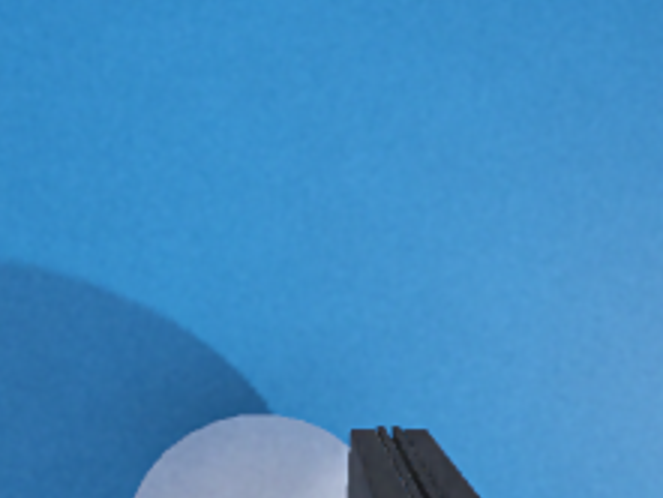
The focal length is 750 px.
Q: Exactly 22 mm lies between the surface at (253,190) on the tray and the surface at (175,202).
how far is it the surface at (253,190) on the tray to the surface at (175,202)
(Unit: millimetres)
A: 22
